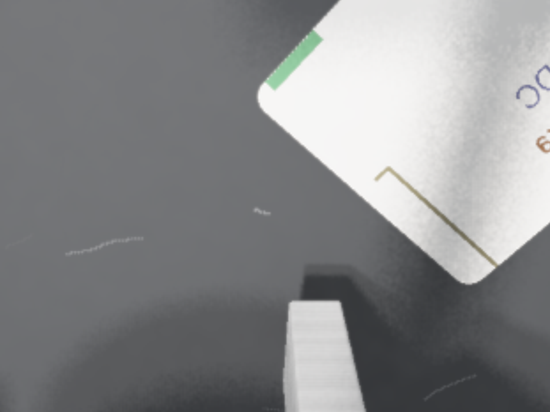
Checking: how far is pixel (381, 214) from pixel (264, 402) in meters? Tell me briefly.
Somewhere around 0.046 metres.
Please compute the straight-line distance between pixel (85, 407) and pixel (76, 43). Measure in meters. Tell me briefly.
They're about 0.073 metres apart.
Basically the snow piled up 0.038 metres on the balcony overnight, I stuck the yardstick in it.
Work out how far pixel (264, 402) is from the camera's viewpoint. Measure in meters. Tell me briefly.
Roughly 0.153 metres from the viewpoint.
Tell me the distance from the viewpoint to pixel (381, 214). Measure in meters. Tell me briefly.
The camera is 0.137 metres from pixel (381, 214).
